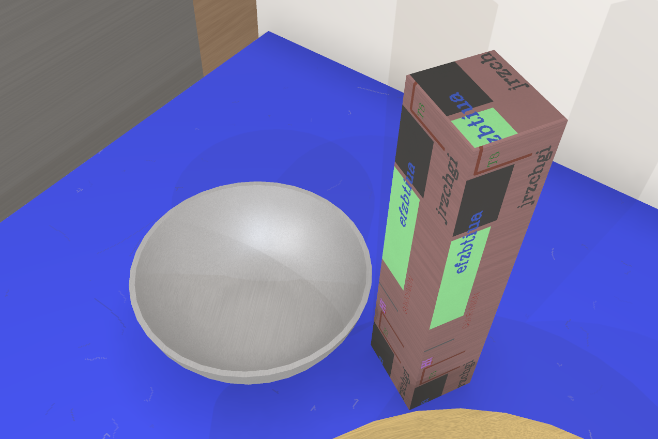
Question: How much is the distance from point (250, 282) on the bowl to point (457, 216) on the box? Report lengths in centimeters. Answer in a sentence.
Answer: A straight line from point (250, 282) on the bowl to point (457, 216) on the box would be 20 cm long.

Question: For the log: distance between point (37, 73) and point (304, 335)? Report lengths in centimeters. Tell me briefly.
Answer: Straight-line distance, point (37, 73) to point (304, 335): 33 cm.

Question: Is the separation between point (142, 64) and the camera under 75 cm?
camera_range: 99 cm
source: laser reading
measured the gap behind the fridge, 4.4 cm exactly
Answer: No.

